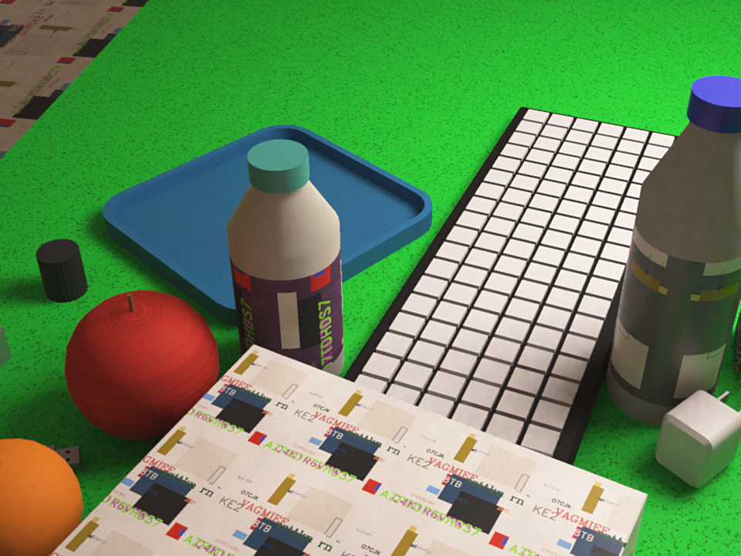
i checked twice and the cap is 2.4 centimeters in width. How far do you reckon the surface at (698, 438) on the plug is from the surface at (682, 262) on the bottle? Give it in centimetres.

8.1 centimeters

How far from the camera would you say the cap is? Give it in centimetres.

57.8 centimeters

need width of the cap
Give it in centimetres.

2.4 centimeters

